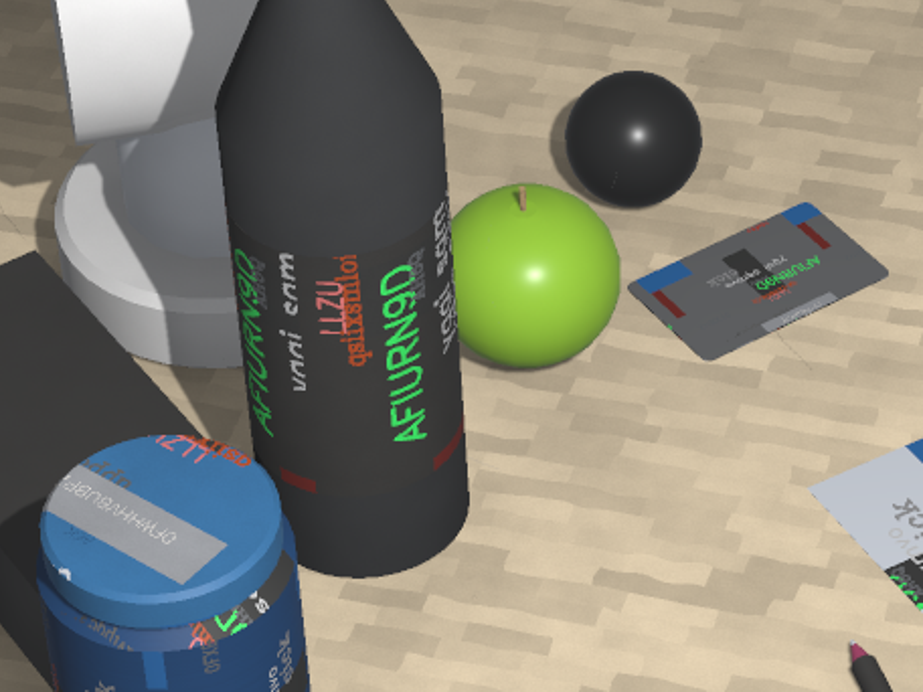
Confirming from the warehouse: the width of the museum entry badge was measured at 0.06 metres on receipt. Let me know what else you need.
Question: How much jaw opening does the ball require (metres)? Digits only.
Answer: 0.05

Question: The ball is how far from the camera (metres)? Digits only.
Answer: 1.59

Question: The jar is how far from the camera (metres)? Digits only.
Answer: 1.3

